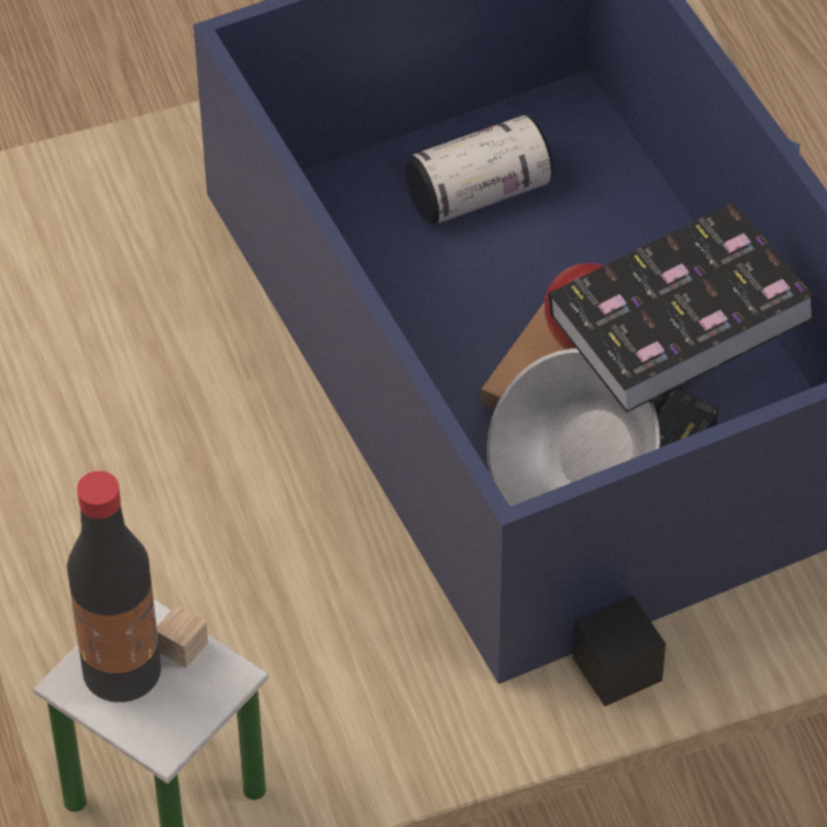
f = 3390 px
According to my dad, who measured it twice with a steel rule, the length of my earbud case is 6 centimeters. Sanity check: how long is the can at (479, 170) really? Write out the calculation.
Distance ≈ 307.6 cm
Endpoints: (410, 194), (548, 144)
Size in the image = √((548 − 410)² + (194 − 144)²) = 147 px
Physical size = distance × size in the image / focal length = 307.6 × 147 / 3390 = 13.3 cm
